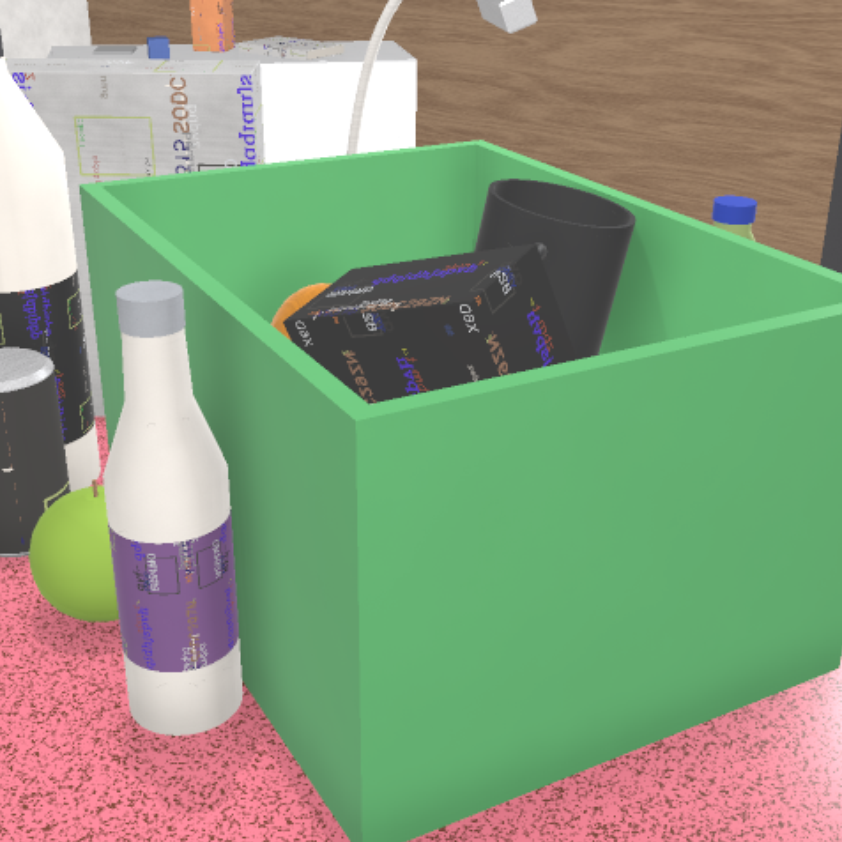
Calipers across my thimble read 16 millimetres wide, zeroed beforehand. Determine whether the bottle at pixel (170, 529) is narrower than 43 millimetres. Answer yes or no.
no
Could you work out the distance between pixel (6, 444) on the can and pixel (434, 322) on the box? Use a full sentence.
From pixel (6, 444) on the can to pixel (434, 322) on the box it is 298 millimetres.
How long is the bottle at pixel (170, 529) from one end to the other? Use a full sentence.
Along its longest axis, the bottle at pixel (170, 529) measures 235 millimetres.
